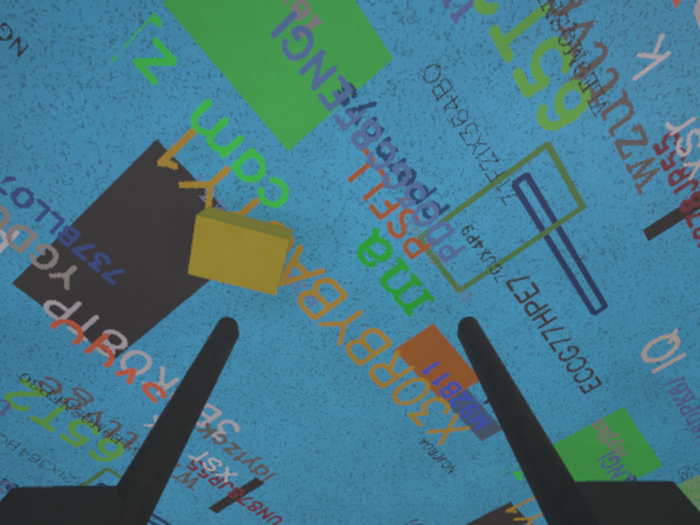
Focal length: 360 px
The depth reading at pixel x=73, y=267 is 0.164 m.
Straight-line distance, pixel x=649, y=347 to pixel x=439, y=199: 0.143 m.
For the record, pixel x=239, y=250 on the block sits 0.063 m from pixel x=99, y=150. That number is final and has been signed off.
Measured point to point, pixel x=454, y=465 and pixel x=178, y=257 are 0.184 m apart.
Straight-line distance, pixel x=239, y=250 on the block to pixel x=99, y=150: 0.063 m.
